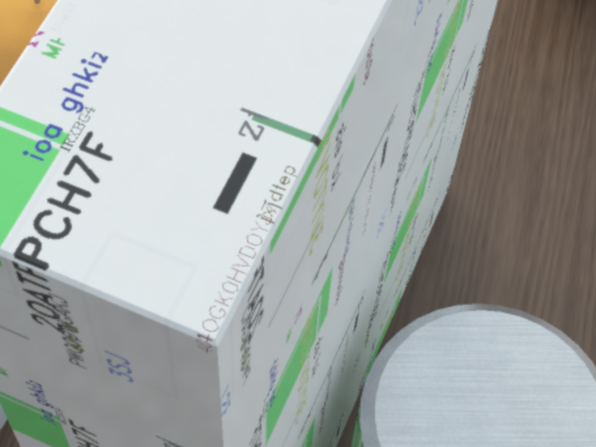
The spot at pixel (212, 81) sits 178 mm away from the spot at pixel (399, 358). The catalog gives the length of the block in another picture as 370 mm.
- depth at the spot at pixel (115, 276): 203 mm
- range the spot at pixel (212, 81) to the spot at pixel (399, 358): 178 mm
